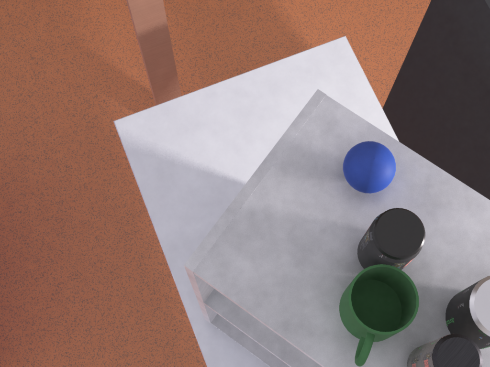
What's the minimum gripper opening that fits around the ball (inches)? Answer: I'd estimate 2.5 in.
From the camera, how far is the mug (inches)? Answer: Depth: 35.7 in.
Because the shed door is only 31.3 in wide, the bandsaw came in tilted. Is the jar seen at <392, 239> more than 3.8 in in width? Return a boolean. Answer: false
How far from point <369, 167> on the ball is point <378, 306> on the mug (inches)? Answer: Close to 6.9 in.
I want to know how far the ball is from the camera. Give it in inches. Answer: 35.4 in or so.
